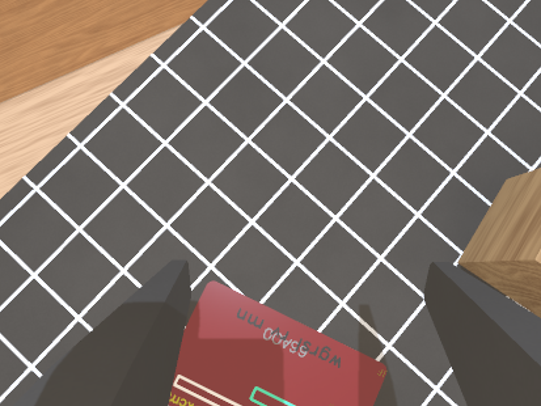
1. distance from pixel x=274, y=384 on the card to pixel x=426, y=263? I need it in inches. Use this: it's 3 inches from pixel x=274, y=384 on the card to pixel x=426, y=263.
3
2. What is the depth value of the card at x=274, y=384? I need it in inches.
6
